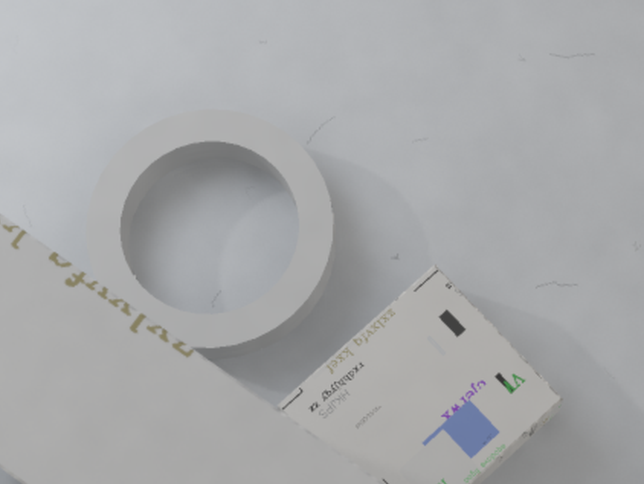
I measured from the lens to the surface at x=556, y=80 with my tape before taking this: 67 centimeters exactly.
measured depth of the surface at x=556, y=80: 67 centimeters
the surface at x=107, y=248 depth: 64.4 centimeters
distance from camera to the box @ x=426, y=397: 62 centimeters
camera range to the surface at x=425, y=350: 62.4 centimeters
